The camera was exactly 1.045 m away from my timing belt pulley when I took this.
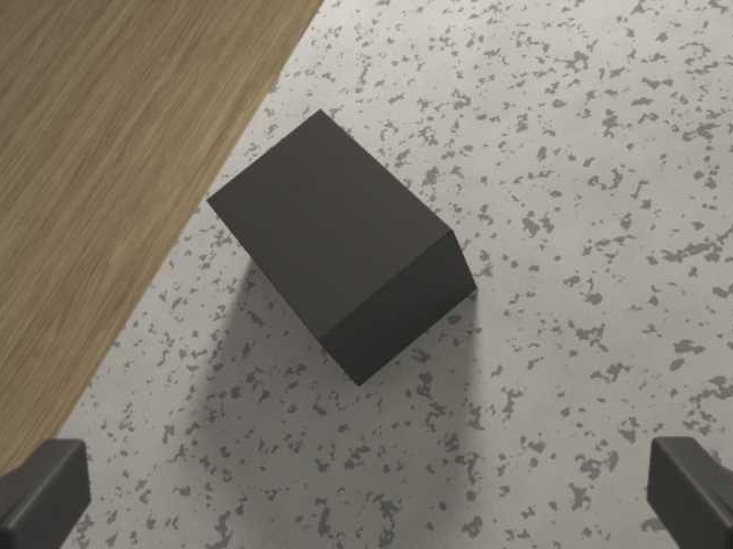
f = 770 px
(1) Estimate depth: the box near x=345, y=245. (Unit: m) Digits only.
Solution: 0.429
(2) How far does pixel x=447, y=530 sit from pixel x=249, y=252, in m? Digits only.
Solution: 0.19
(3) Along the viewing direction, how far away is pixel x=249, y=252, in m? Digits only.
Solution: 0.449
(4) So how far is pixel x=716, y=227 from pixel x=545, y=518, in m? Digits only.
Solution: 0.191
